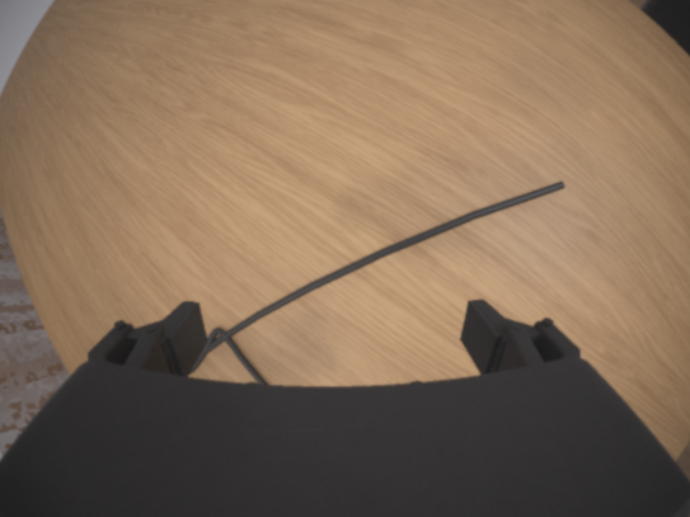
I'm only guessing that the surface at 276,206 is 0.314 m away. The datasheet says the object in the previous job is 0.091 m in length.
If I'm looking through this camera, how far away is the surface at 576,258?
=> It's about 0.207 m away.
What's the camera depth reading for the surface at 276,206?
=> It's about 0.255 m away.
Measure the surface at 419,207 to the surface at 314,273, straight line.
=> My estimate is 0.1 m.
